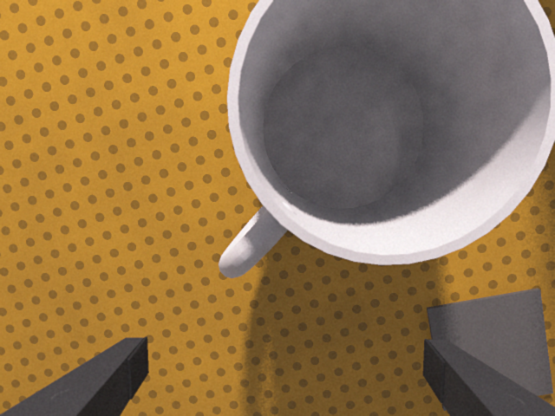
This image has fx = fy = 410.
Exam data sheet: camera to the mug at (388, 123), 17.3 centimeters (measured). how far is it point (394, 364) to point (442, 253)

11.5 centimeters.

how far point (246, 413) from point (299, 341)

4.4 centimeters.

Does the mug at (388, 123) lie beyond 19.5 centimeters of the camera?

No.

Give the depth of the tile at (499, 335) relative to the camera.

18.4 centimeters.

